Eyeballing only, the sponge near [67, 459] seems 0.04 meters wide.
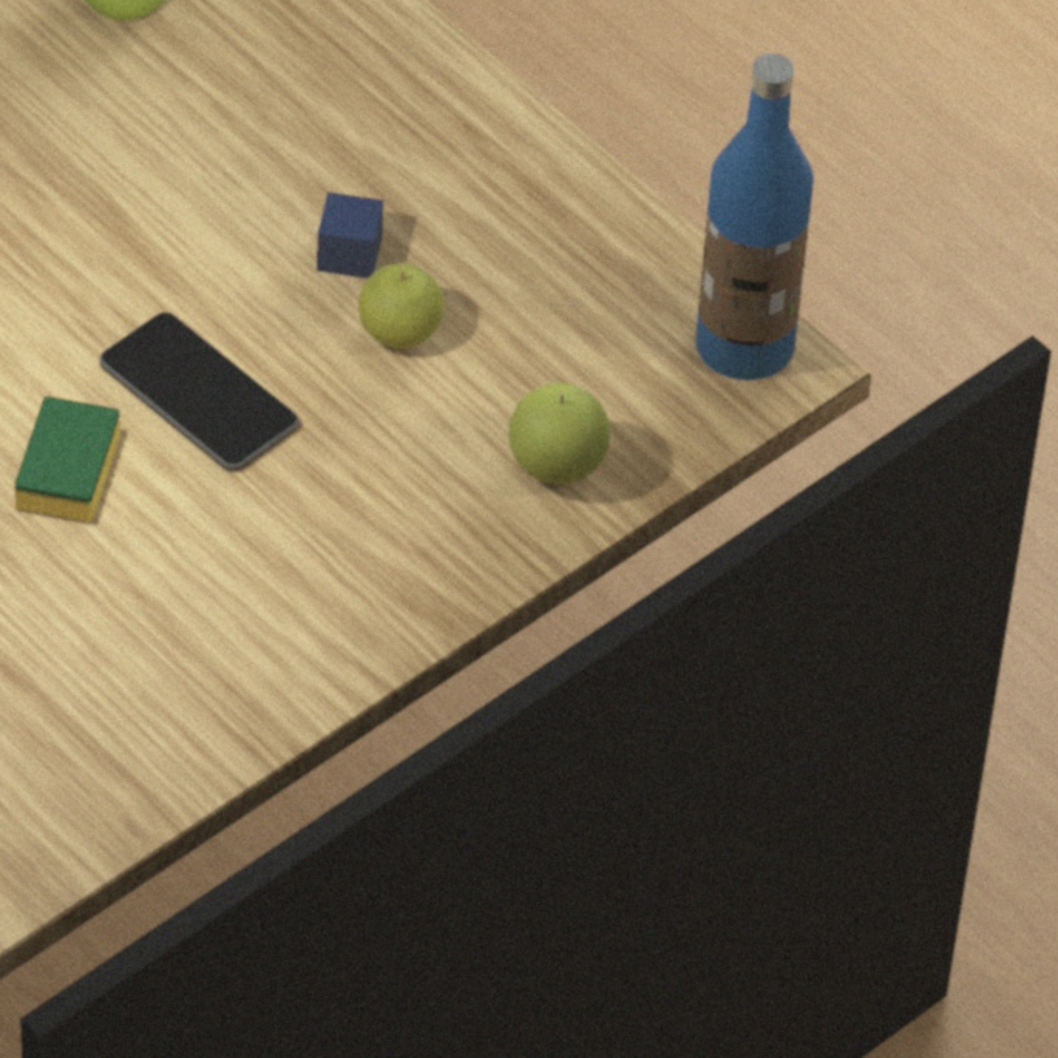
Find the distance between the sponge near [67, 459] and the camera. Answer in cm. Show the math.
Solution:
True size ≈ 6.3 cm
Endpoints: (28, 445), (107, 471)
Apparent size = √((107 − 28)² + (471 − 445)²) = 83 px
Focal length ≈ 6010 px
Distance = focal length × true size ÷ apparent size = 6010 × 6.3 ÷ 83 = 456.2 cm
